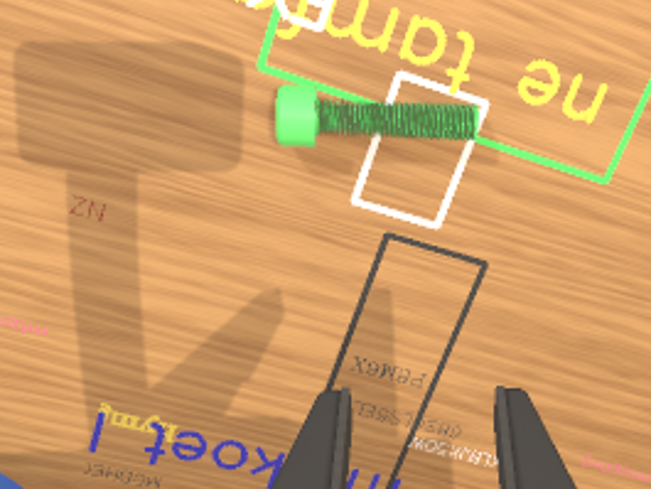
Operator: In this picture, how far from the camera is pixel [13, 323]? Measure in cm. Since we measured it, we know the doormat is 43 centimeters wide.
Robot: 23.4
